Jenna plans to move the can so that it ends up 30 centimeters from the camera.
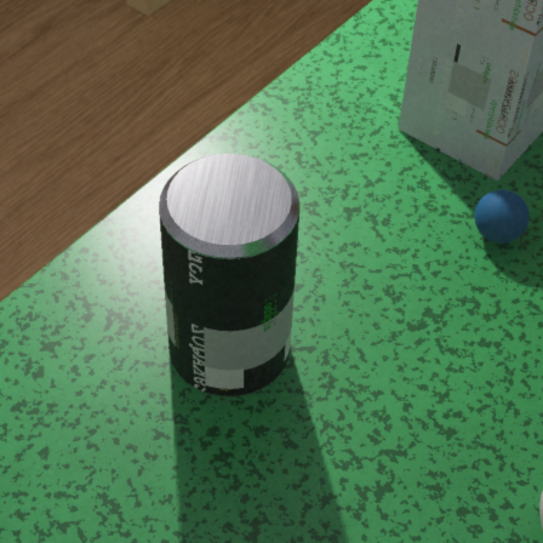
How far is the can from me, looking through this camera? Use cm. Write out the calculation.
True size ≈ 6.3 cm
Edge pixels: (164, 275), (295, 275)
Apparent size = 295 − 164 = 131 px
Focal length ≈ 1130 px
Distance from the camera = focal length × true size / apparent size = 1130 × 6.3 / 131 = 54.3 cm
